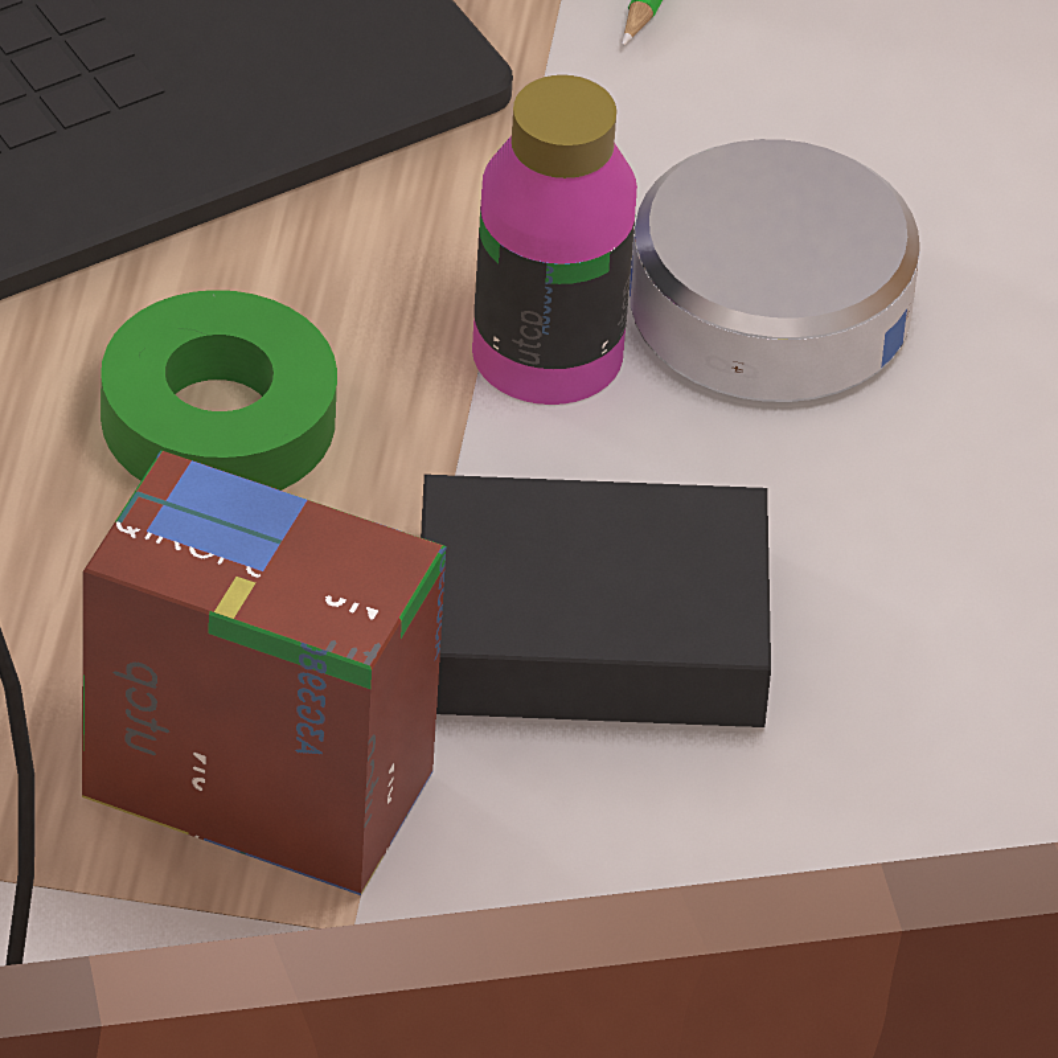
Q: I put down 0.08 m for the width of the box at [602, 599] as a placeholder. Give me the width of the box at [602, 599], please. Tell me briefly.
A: That'd be about 0.09 m.
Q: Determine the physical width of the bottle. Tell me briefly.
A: 0.04 m or so.
